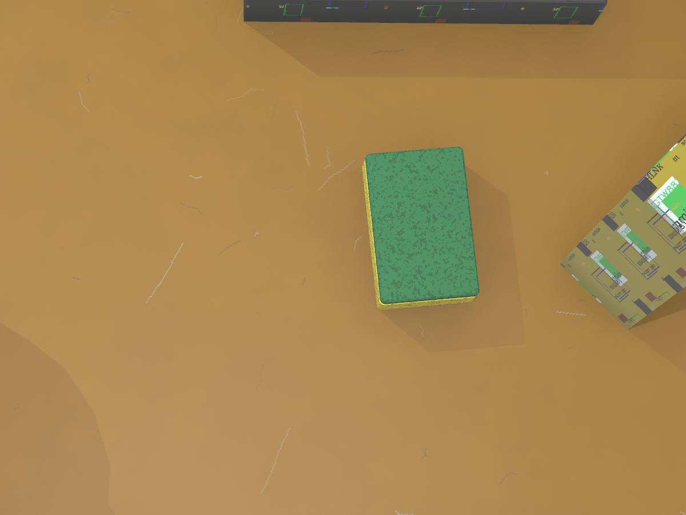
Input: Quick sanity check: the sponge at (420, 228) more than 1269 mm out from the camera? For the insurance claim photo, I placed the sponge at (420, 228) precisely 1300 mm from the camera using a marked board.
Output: Yes
